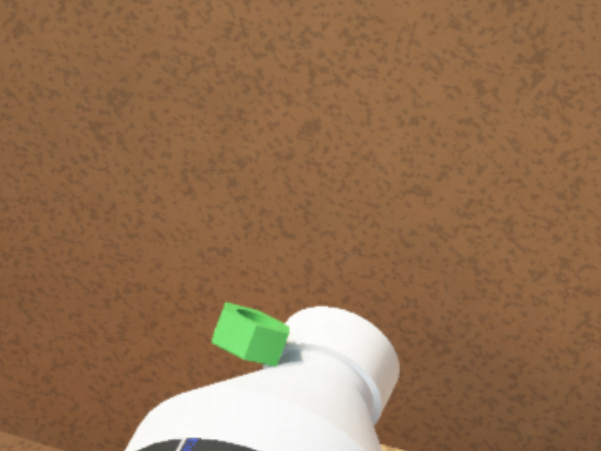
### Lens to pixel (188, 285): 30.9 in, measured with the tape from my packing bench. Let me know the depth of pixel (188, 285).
30.9 in.

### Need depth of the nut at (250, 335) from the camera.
~27.1 in.

